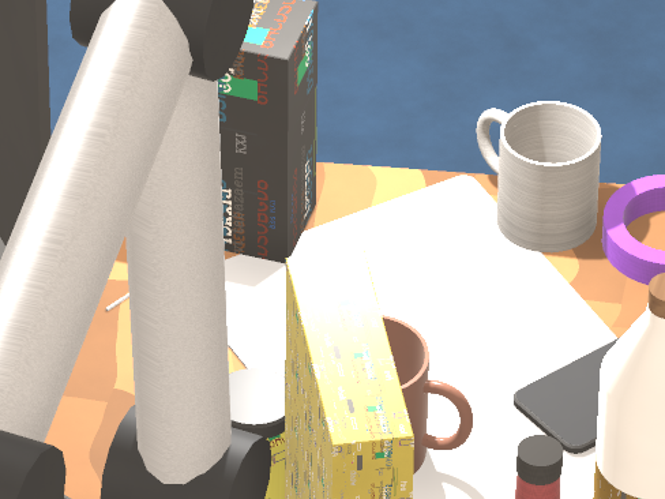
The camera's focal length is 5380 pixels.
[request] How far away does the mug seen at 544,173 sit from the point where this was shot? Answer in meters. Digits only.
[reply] 4.04
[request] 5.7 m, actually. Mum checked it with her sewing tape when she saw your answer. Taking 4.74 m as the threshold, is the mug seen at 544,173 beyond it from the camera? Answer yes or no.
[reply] Yes.
